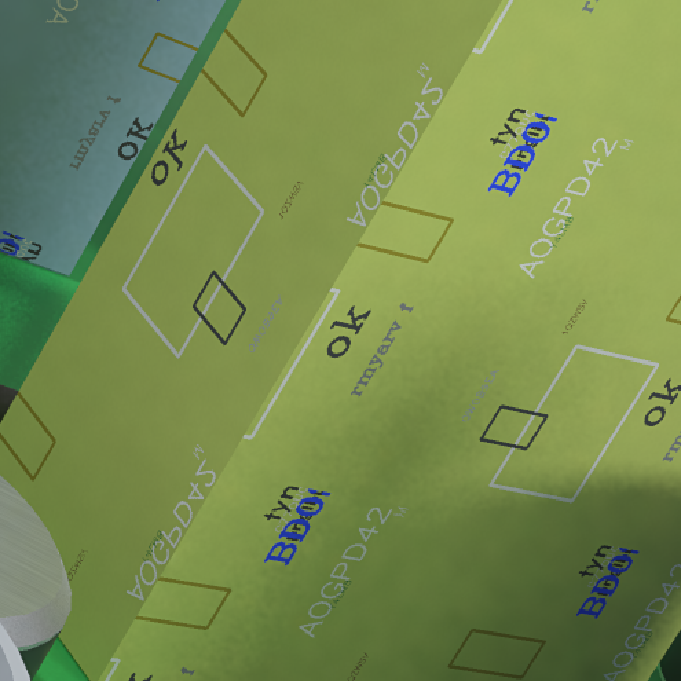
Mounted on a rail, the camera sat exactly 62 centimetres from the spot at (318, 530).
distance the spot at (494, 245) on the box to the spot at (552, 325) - 2.2 centimetres
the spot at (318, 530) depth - 62 centimetres
